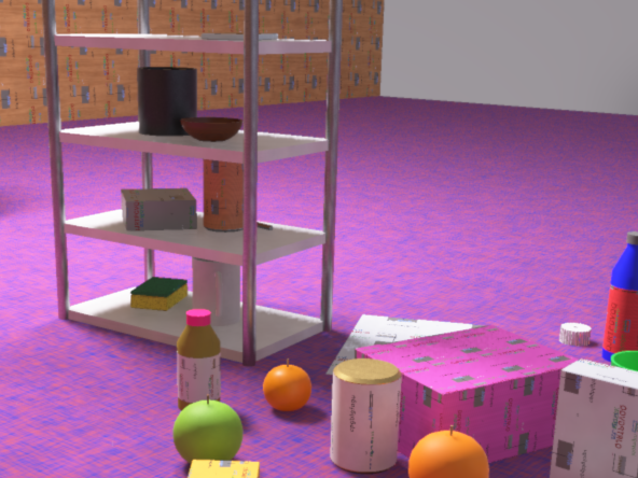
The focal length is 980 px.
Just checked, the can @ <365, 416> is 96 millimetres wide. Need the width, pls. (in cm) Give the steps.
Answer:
Actual span ≈ 9.6 cm (your figure)
Answer: 9.6 cm
